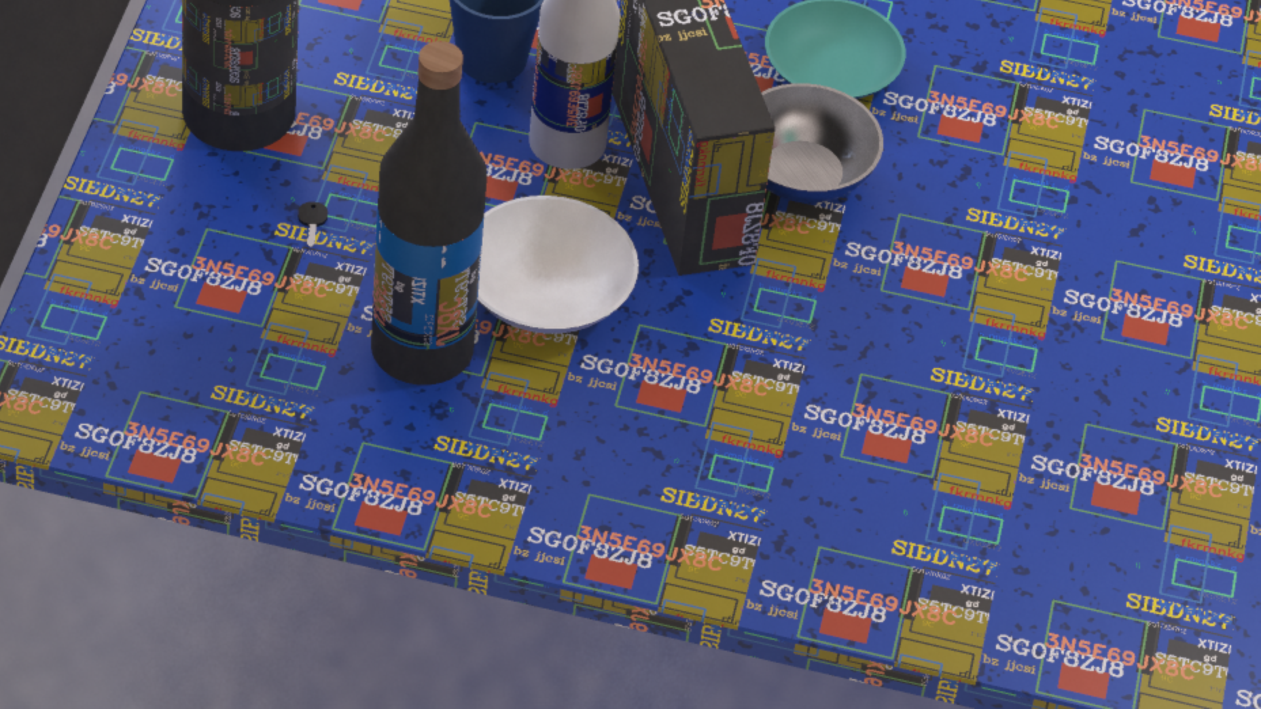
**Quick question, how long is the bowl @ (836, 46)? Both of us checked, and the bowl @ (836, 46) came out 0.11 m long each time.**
0.11 m

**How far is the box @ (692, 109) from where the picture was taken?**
2.91 m

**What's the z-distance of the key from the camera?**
3.01 m

